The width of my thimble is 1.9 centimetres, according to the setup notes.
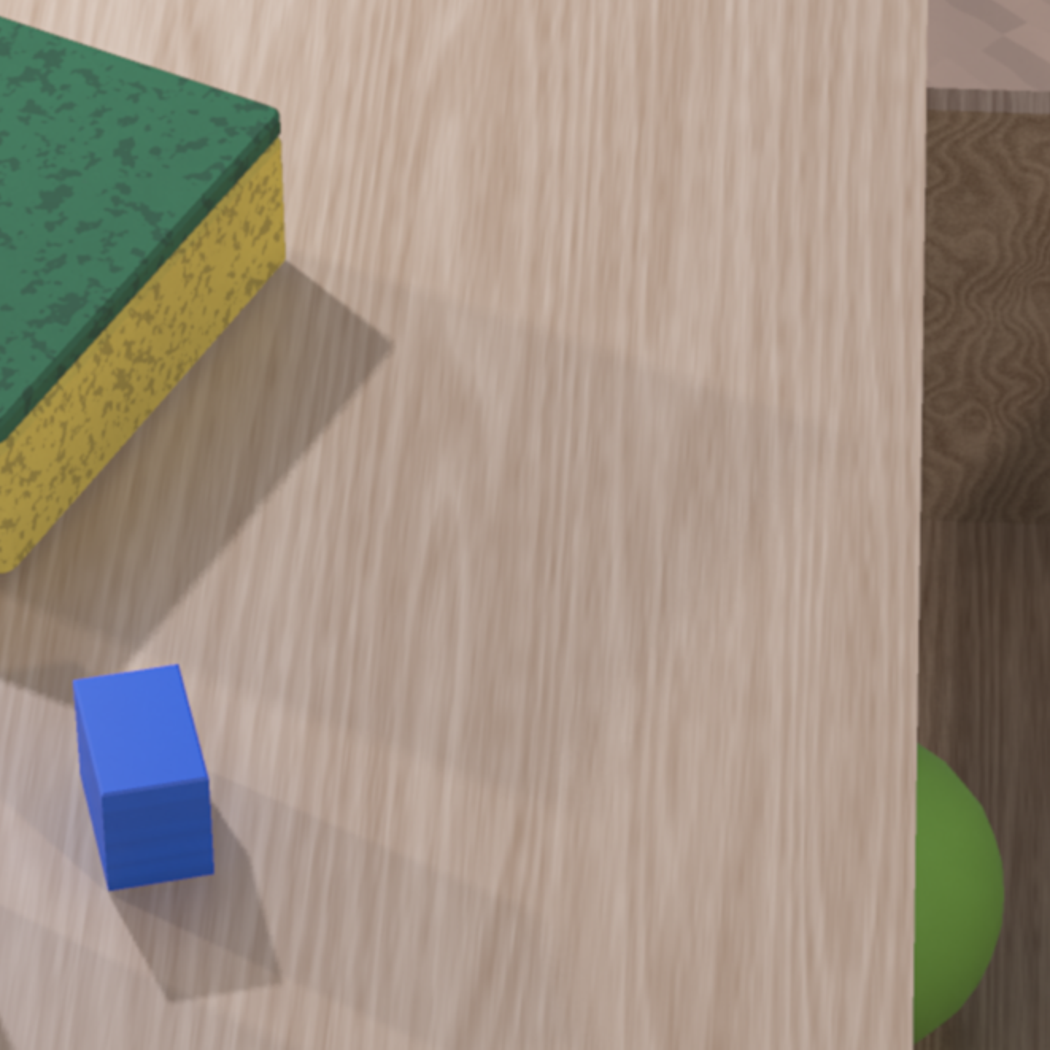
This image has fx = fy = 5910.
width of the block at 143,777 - 2.2 centimetres
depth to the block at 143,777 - 107 centimetres
